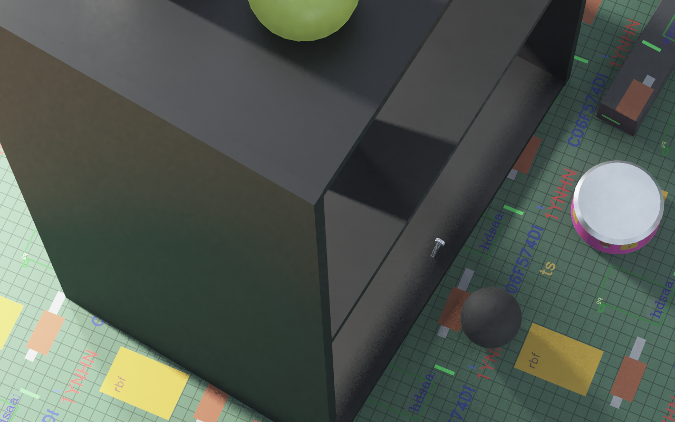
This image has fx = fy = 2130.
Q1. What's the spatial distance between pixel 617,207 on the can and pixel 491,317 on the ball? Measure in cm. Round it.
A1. 17 cm

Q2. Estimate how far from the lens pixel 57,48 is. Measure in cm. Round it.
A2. 139 cm

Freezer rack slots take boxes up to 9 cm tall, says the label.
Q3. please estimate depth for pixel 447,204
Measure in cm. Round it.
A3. 202 cm

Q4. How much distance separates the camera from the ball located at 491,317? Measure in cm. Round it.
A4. 194 cm

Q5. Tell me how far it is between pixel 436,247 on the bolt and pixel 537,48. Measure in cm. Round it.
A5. 22 cm

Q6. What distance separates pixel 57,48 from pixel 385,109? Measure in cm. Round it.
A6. 40 cm

